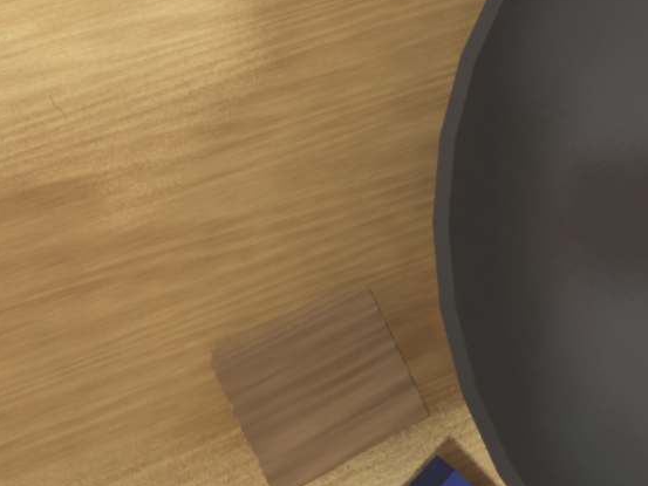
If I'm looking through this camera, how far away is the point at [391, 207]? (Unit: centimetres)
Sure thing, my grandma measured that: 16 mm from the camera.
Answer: I think there's been a mix-up: it looks like 16.3 centimeters, not 16 mm.
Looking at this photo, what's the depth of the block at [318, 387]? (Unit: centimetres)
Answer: 13.1 centimeters.
